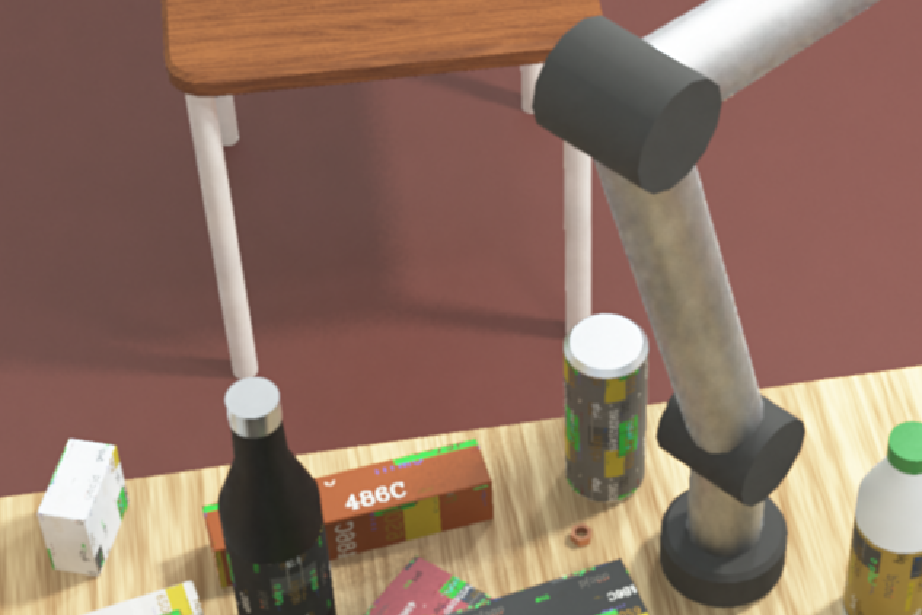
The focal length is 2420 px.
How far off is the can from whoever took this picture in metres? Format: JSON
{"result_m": 1.51}
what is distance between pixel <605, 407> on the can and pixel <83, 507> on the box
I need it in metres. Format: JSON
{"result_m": 0.33}
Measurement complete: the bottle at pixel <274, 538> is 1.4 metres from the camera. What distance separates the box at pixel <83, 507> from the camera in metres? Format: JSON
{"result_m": 1.51}
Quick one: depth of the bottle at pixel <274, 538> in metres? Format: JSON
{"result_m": 1.4}
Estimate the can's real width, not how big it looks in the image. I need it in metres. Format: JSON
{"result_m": 0.05}
